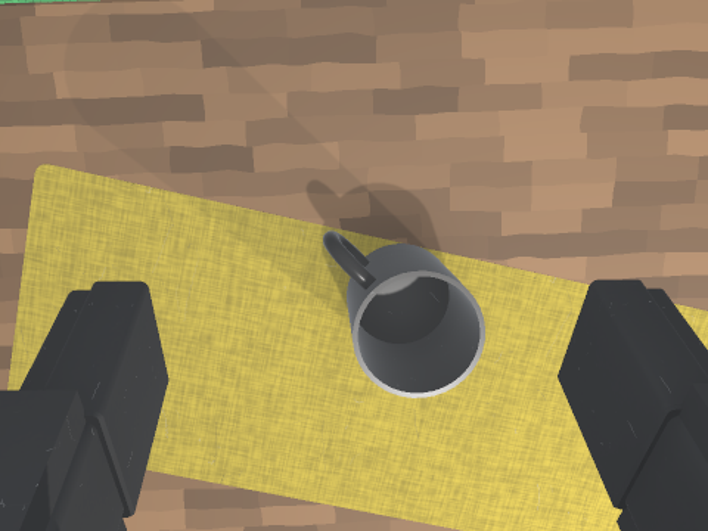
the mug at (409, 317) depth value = 42.8 cm
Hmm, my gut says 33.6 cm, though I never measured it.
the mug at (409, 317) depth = 42.8 cm
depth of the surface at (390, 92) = 40 cm
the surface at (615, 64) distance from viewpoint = 40.3 cm
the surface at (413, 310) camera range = 42.7 cm
